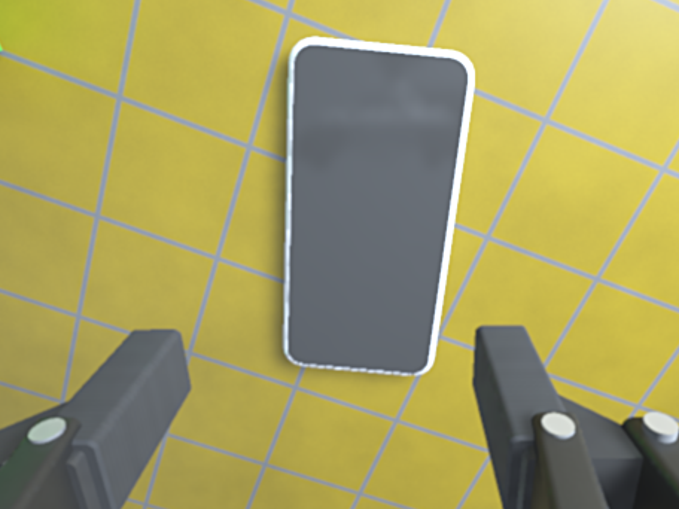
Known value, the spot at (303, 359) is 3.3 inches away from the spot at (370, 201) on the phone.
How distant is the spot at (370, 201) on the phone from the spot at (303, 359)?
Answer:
3.3 inches
